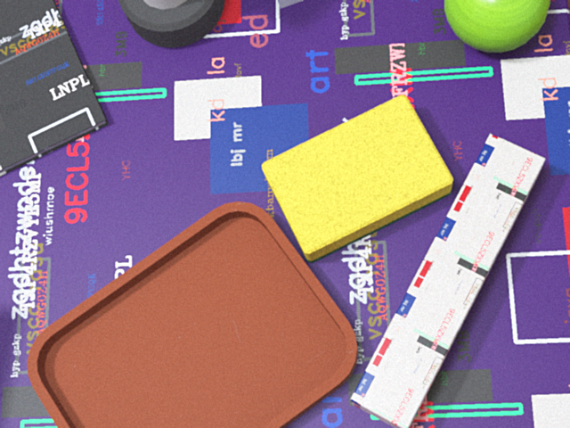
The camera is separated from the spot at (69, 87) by 745 mm.
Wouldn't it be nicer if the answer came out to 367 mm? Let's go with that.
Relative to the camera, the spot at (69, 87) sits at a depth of 745 mm.
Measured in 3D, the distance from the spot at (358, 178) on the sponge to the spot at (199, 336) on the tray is 154 mm.
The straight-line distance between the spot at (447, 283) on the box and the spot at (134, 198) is 236 mm.
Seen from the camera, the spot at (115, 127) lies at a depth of 743 mm.
